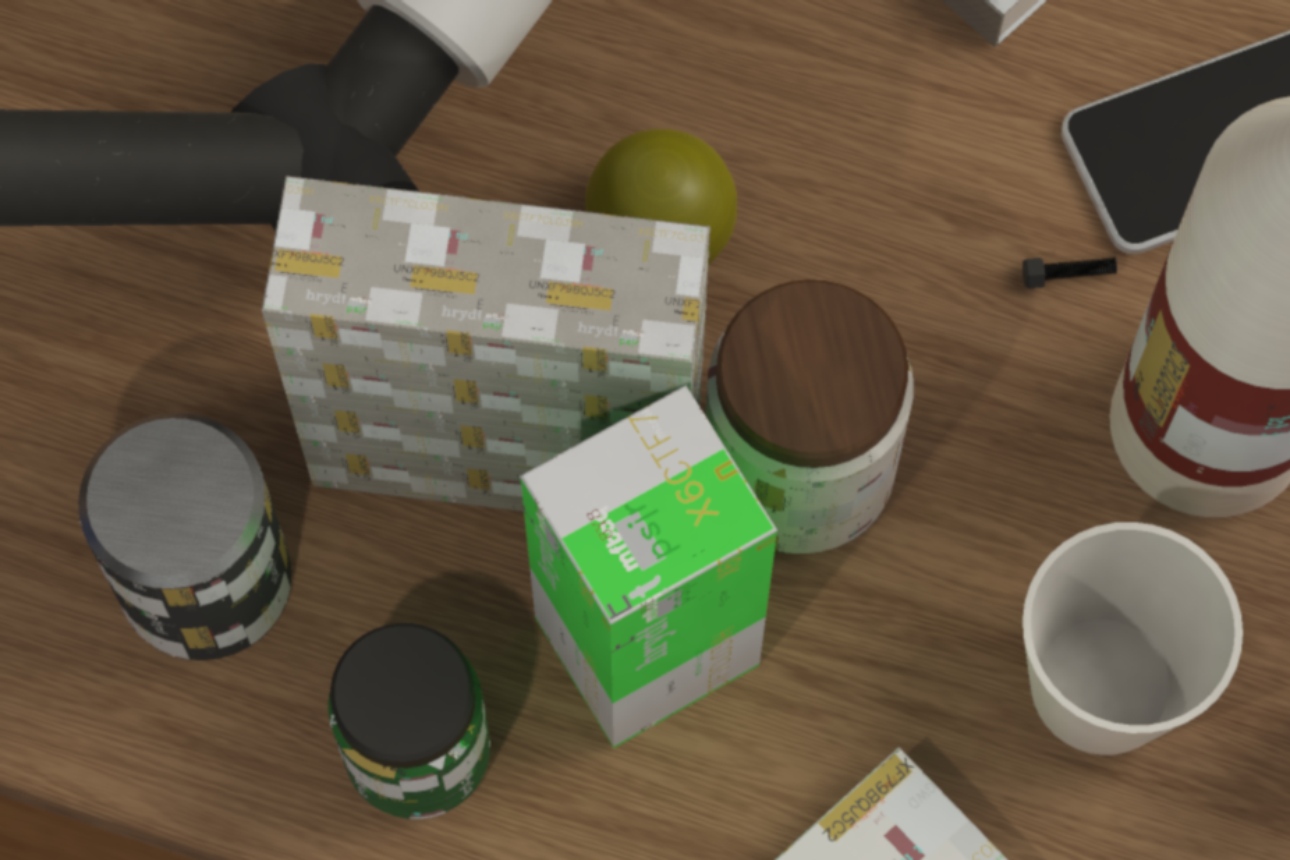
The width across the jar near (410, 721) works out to 0.06m.
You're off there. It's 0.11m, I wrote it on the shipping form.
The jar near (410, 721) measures 0.11m across.
